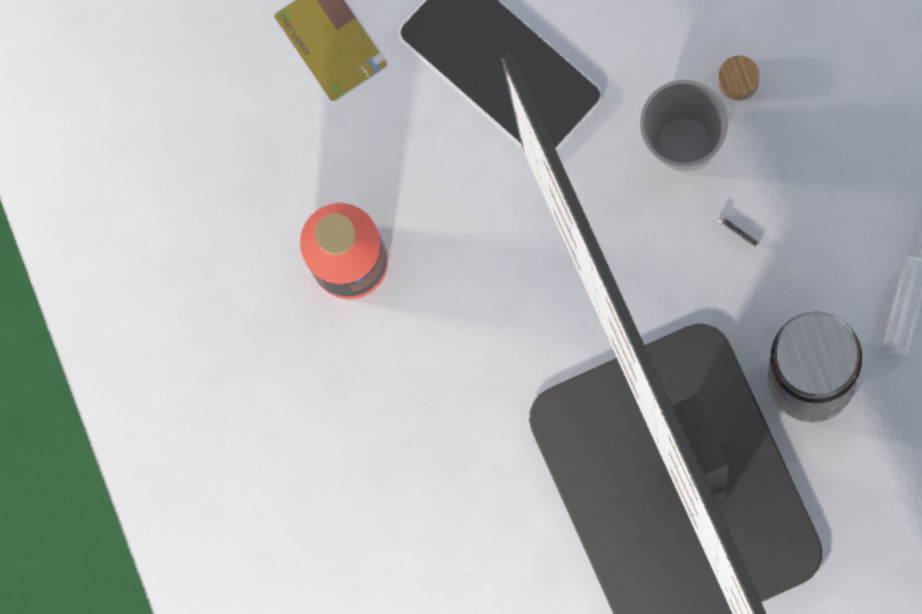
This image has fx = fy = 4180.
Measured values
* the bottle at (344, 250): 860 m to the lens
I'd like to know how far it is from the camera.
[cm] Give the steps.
860 m can't be right, so I'll go by the picture.
True size: about 5.9 cm
Edge pixels: (310, 268), (378, 234)
Size in the image = sqrt((378 - 310)^2 + (268 - 234)^2) = 76 px
Distance = focal length * true size / size in the image = 4180 * 5.9 / 76 = 324.5 cm
